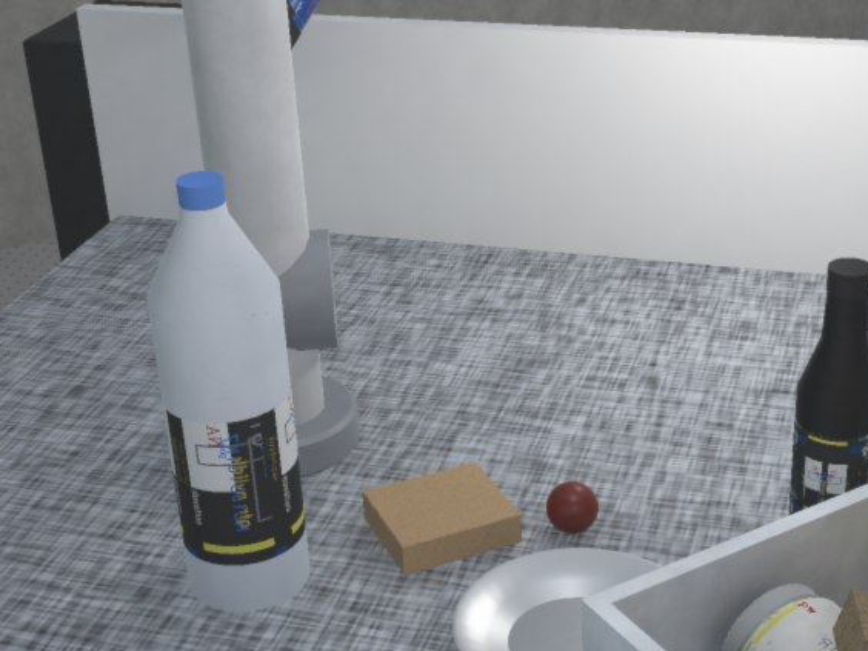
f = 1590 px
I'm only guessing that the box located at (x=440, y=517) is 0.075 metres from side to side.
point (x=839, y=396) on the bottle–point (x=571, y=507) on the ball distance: 0.22 metres
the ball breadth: 0.038 metres
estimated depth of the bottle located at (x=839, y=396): 1.078 metres
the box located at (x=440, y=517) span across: 0.099 metres
